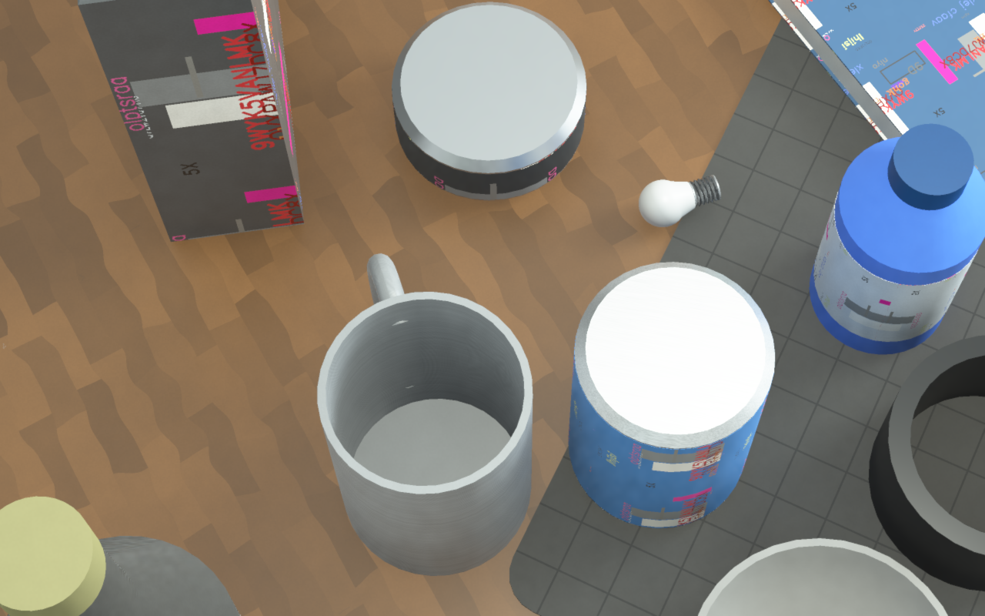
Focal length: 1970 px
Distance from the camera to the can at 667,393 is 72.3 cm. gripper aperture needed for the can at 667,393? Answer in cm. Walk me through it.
Distance = 72.3 cm (as stated)
Endpoints: (571, 386), (764, 404)
Apparent size = sqrt((764 - 571)^2 + (404 - 386)^2) = 194 px
Real size = distance * apparent size / focal length = 72.3 * 194 / 1970 = 7.1 cm
